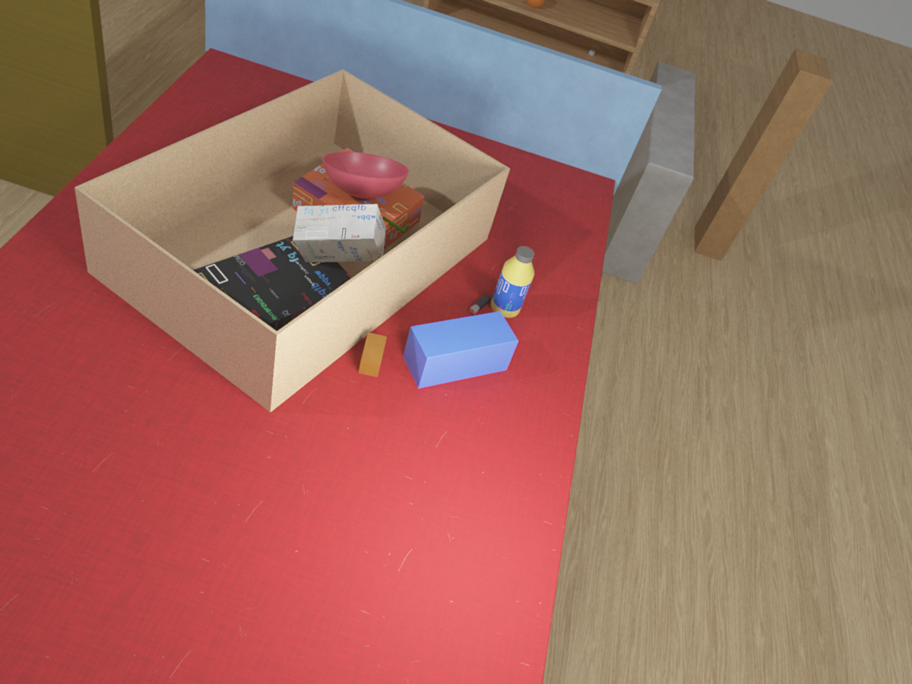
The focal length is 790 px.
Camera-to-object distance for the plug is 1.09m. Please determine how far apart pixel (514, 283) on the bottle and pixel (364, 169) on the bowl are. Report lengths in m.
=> about 0.28m
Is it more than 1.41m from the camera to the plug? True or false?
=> false
